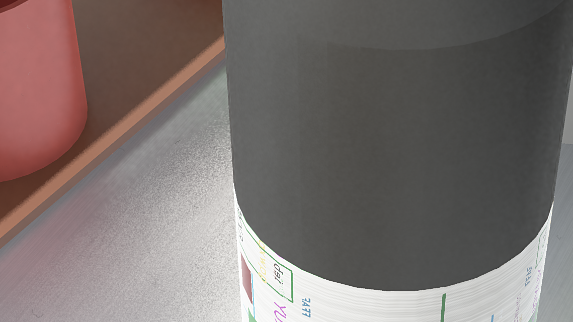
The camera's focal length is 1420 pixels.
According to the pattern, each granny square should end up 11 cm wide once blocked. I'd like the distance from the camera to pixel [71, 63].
60.9 cm
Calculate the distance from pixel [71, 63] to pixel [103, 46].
7.4 cm
